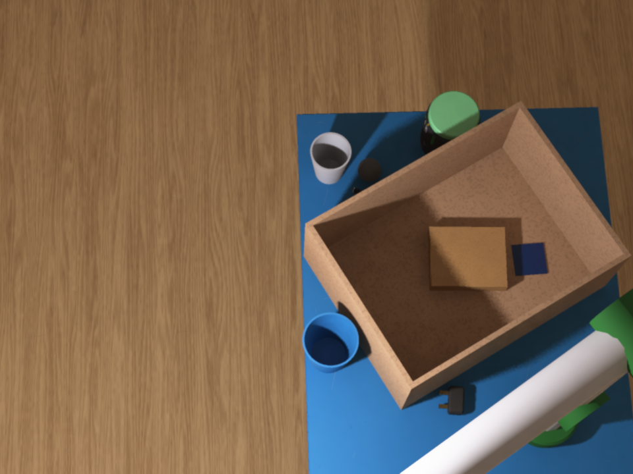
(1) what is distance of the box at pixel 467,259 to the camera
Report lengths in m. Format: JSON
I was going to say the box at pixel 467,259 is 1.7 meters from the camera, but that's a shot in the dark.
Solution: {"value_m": 2.09}
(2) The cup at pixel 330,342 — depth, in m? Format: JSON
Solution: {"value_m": 2.06}
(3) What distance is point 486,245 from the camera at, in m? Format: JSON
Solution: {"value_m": 2.09}
